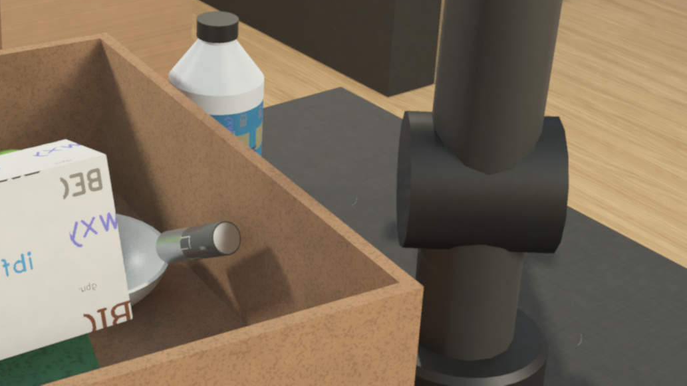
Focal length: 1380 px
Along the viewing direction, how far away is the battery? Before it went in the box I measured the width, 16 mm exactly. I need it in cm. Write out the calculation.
True span: about 1.6 cm (given)
Edge pixels: (196, 226), (200, 258)
Apparent span = sqrt((200 - 196)^2 + (258 - 226)^2) = 32 px
Distance = focal length * true span / apparent span = 1380 * 1.6 / 32 = 69.0 cm
